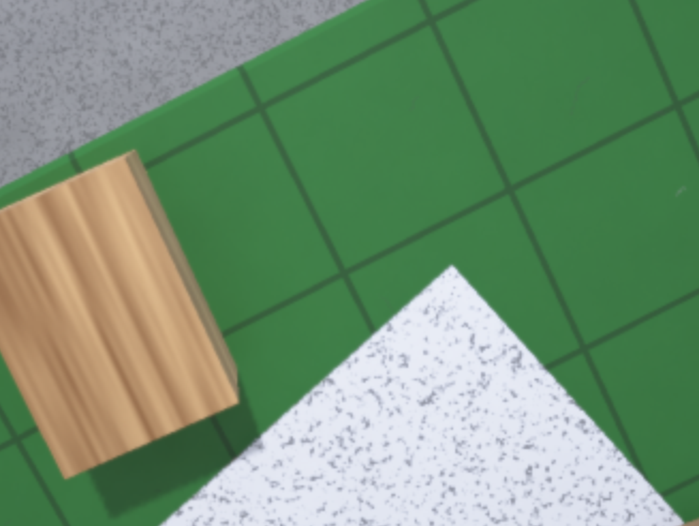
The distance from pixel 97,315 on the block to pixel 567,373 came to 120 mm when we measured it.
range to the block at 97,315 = 181 mm
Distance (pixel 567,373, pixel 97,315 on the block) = 120 mm
